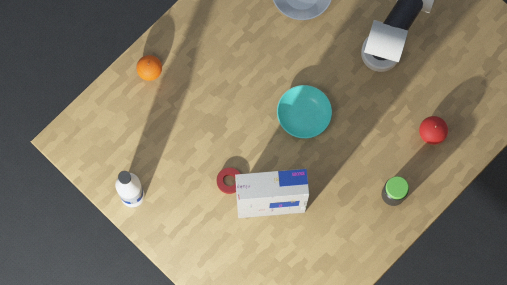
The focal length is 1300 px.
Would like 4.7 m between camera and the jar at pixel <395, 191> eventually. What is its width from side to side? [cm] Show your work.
Depth ≈ 319.3 cm
Endpoints: (385, 184), (405, 197)
Size in the image = √((405 - 385)² + (197 - 184)²) = 24 px
Real size = depth × size in the image / focal length = 319.3 × 24 / 1300 = 5.9 cm
